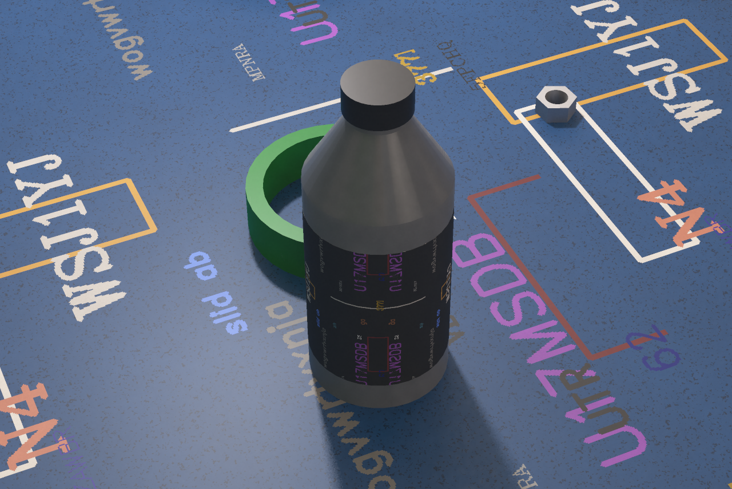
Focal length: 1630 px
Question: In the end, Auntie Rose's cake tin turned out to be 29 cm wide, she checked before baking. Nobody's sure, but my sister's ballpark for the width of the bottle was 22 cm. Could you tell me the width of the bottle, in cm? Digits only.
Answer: 6.3

